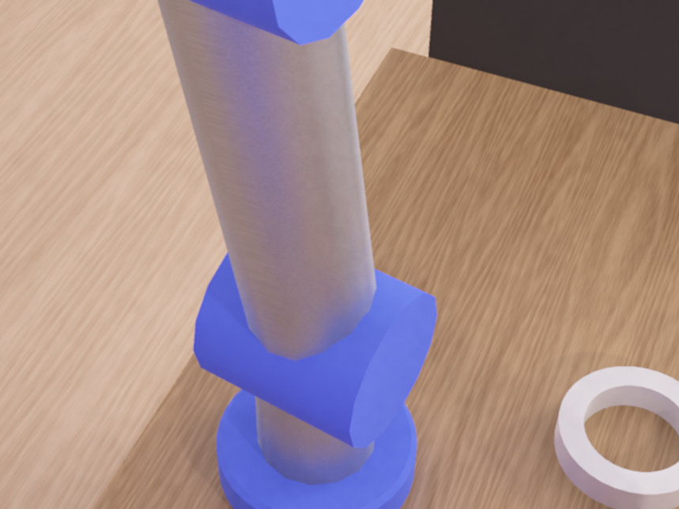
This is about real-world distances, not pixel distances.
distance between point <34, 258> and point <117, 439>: 0.399 metres
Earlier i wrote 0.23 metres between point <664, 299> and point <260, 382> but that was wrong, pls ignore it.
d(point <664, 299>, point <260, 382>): 0.398 metres
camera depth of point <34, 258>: 2.163 metres
